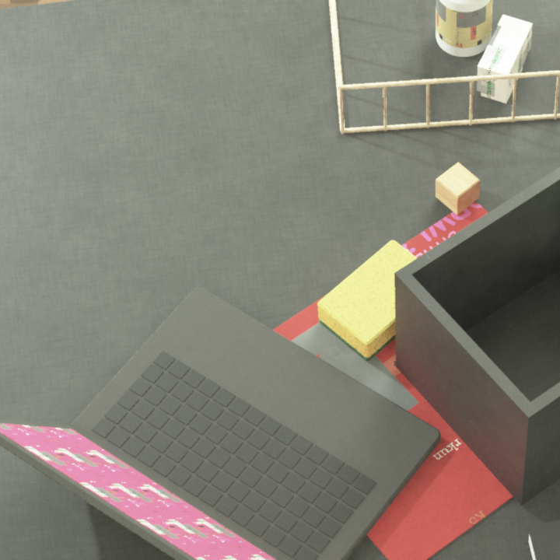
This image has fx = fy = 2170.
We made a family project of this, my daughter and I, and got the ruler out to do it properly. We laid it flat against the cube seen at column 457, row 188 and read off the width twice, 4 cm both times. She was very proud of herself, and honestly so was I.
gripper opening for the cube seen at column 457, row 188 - 4 cm
